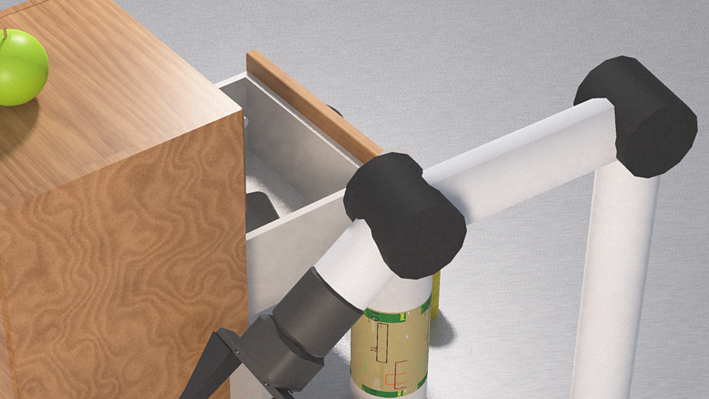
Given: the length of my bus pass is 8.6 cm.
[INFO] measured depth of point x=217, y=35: 235 cm
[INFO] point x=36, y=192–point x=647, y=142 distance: 48 cm
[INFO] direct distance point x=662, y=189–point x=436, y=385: 42 cm
